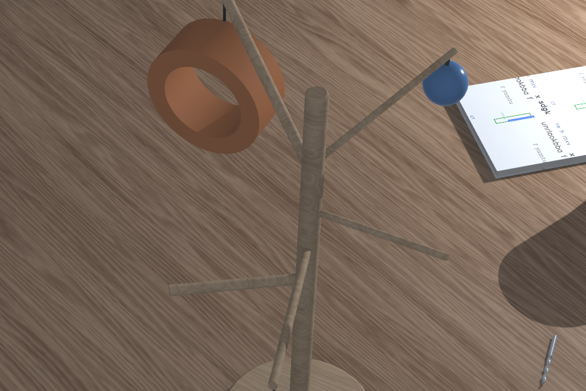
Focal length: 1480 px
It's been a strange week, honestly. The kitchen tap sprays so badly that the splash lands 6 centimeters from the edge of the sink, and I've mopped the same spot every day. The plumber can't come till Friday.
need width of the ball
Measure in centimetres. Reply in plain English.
My estimate is 4 centimeters.
